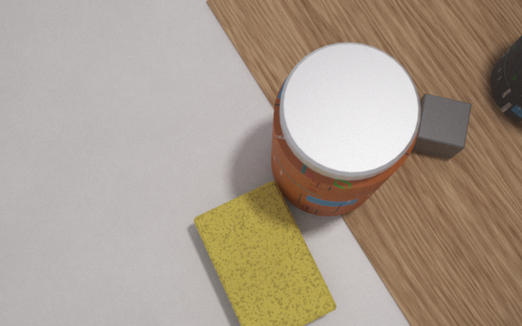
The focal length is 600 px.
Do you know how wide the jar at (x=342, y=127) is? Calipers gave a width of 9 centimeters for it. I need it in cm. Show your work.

True size = 9.0 cm (given)
Answer: 9.0 cm
